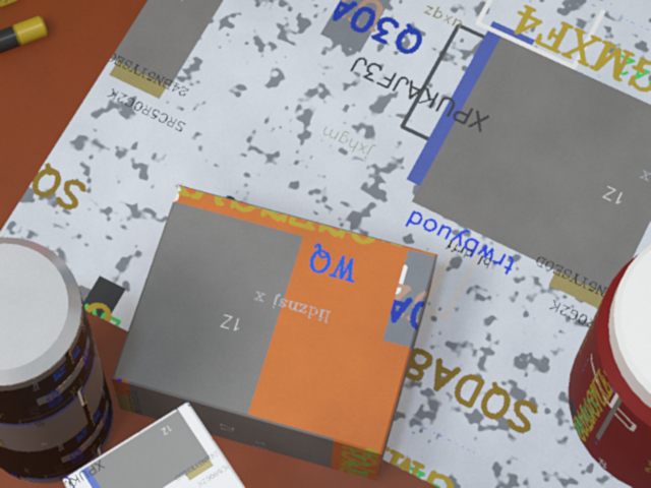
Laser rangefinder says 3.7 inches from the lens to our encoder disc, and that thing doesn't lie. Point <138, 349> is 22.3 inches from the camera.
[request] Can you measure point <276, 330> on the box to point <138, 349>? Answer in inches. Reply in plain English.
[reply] In the real scene, point <276, 330> on the box and point <138, 349> are separated by 1.7 inches, point to point.
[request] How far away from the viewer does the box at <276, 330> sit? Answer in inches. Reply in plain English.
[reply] Seen from the camera, the box at <276, 330> lies at a depth of 22.4 inches.
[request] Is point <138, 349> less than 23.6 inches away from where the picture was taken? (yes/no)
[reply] yes
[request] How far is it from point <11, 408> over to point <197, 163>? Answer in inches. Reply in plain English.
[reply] Measured in 3D, the distance from point <11, 408> to point <197, 163> is 5.9 inches.
